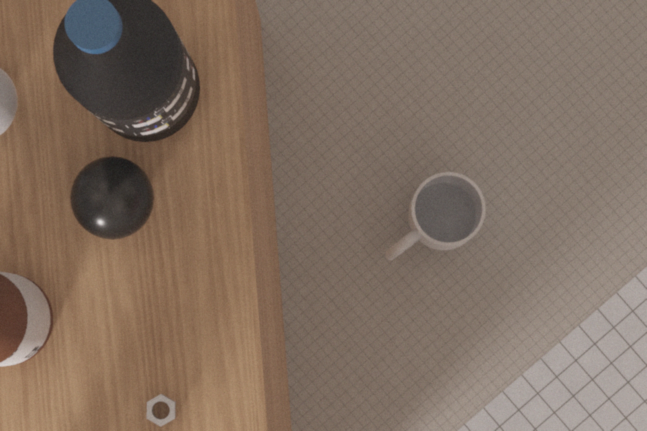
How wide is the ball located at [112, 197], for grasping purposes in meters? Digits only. 0.056
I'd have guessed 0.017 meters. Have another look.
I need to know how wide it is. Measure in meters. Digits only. 0.056
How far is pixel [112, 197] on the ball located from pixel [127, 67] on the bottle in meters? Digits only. 0.186
